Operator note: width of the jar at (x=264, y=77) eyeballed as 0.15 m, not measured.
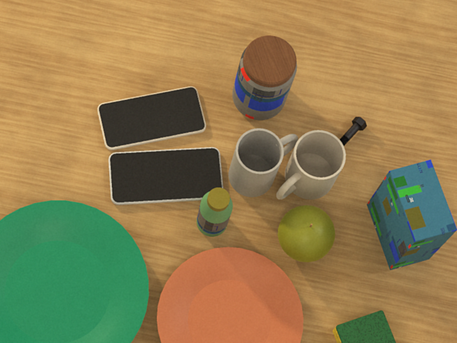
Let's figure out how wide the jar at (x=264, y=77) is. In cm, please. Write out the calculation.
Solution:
Depth ≈ 178.1 cm
Endpoints: (238, 69), (290, 86)
Span in pixels = √((290 − 238)² + (86 − 69)²) = 55 px
Focal length ≈ 1290 px
Real span = depth × span in pixels ÷ focal length = 178.1 × 55 ÷ 1290 = 7.6 cm
